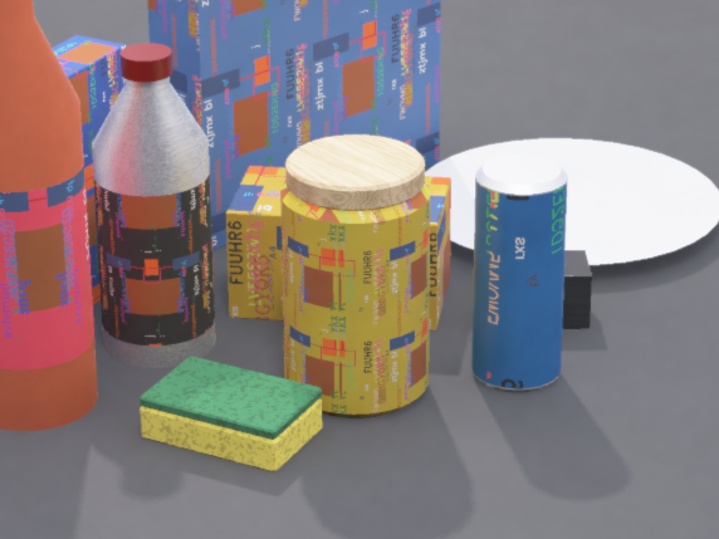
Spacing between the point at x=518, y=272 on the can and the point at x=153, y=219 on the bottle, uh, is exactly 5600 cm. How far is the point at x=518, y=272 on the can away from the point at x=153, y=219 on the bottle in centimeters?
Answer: It looks closer to 22 cm, so I'd double-check that 5600 cm.
